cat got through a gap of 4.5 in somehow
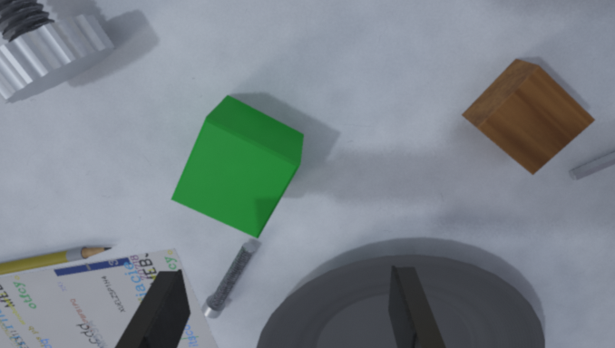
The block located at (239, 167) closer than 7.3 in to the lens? yes
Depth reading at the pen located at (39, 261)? about 8.7 in
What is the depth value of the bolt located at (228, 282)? about 8.7 in
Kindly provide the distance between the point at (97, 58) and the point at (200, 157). about 2.6 in
